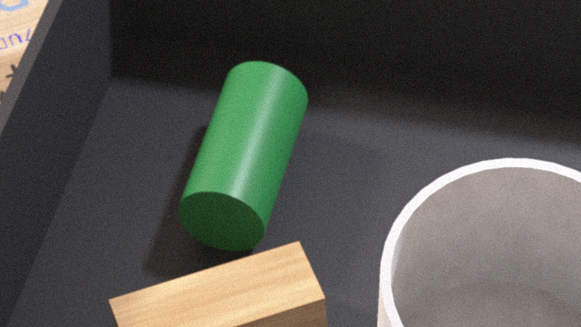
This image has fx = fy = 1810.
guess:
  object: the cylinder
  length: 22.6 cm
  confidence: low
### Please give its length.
about 7.9 cm

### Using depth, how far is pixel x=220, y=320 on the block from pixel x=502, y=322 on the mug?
about 11 cm

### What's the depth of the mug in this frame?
about 62.8 cm

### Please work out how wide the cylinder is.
about 3.5 cm

